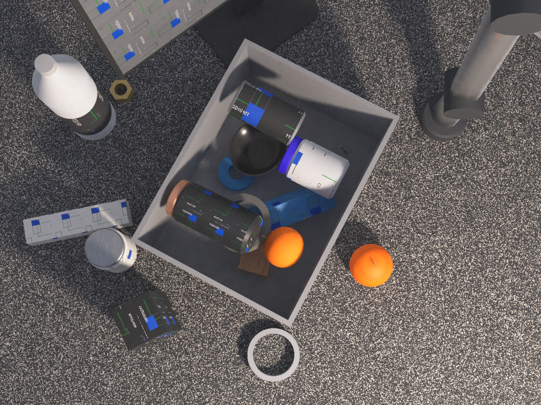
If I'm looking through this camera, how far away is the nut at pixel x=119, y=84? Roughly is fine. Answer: 56 inches
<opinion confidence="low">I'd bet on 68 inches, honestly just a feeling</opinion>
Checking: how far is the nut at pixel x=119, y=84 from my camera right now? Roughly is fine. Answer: 56 inches
